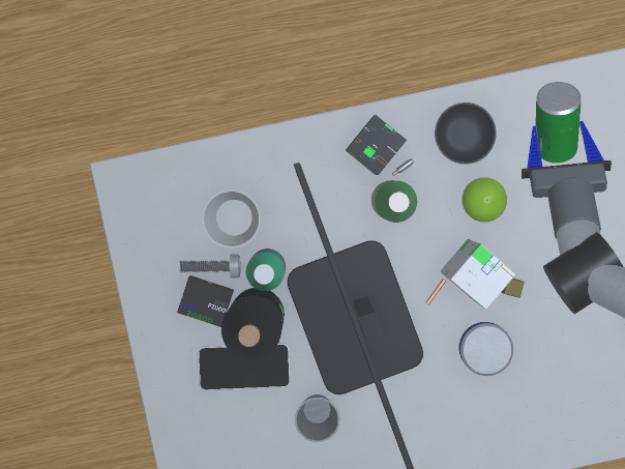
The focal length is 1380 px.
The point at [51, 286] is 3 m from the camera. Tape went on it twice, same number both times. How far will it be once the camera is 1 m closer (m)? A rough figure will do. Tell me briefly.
That comes to 2 m.
